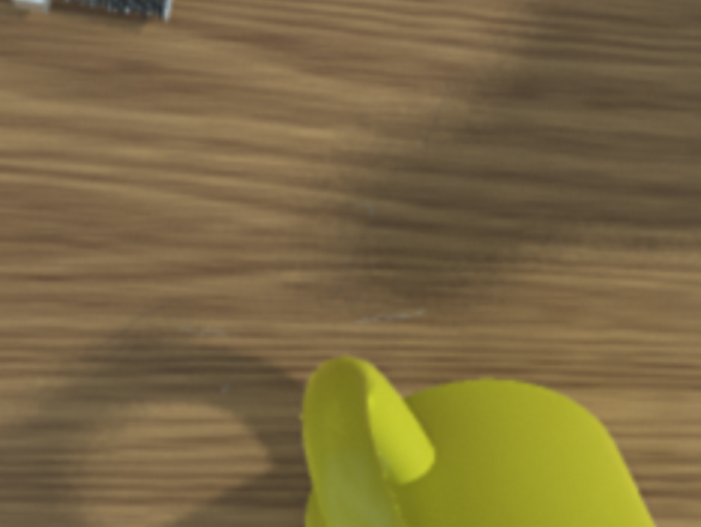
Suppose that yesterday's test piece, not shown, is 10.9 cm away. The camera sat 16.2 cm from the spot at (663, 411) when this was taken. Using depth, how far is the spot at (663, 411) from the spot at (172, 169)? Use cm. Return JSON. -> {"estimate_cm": 8.5}
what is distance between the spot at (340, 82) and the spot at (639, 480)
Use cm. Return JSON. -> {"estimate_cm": 8.5}
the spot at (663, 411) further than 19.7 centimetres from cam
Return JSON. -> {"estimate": false}
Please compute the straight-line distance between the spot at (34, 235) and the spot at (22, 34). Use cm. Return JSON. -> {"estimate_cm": 2.7}
